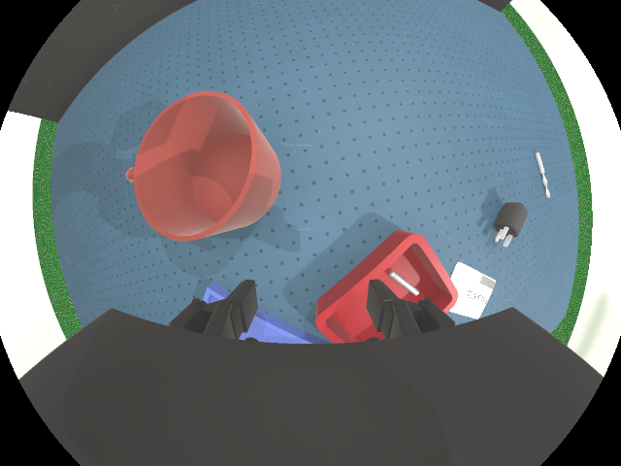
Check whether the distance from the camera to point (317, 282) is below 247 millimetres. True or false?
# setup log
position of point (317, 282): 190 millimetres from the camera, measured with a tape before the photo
true
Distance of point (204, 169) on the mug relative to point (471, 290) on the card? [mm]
331 millimetres
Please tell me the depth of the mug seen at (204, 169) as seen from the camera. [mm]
174 millimetres
